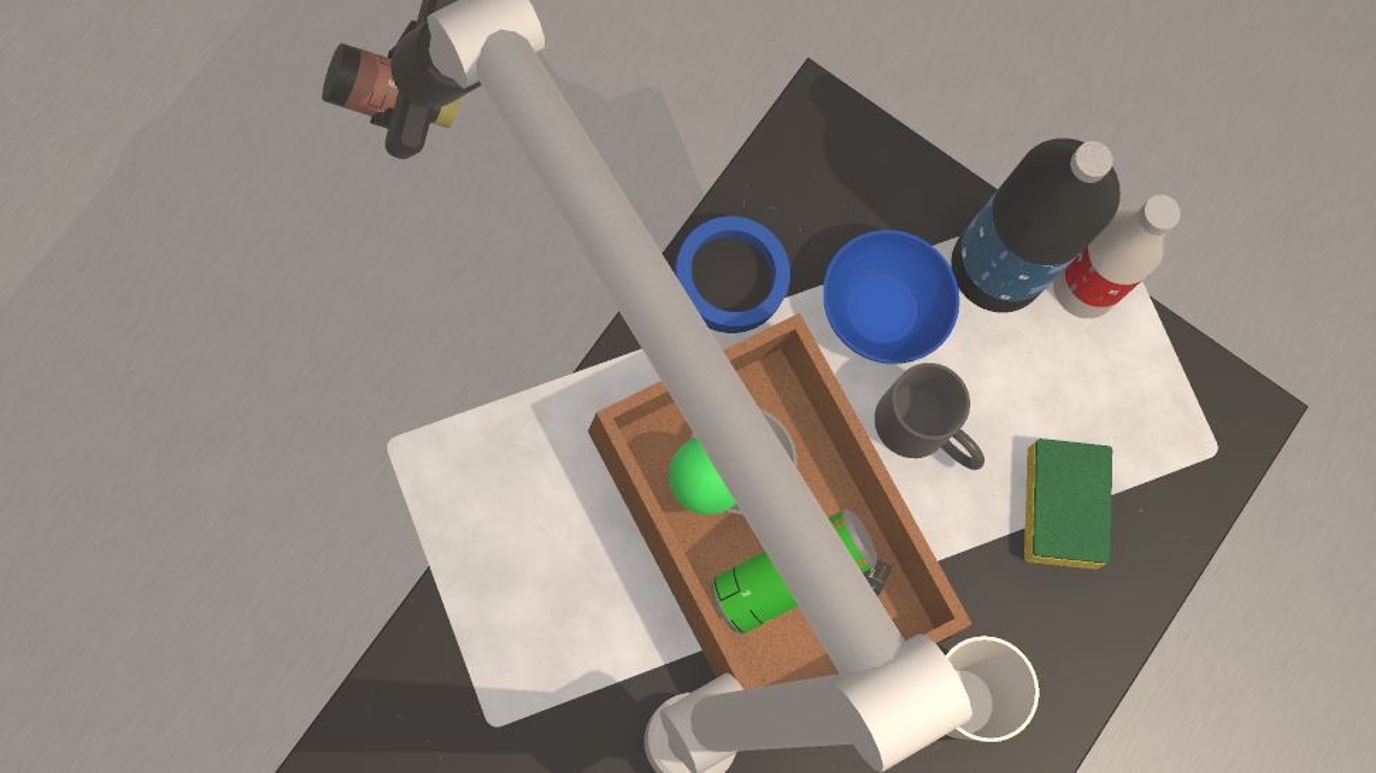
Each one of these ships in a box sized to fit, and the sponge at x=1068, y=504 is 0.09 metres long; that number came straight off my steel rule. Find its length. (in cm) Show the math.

Real size ≈ 9.0 cm, as given
Answer: 9.0 cm
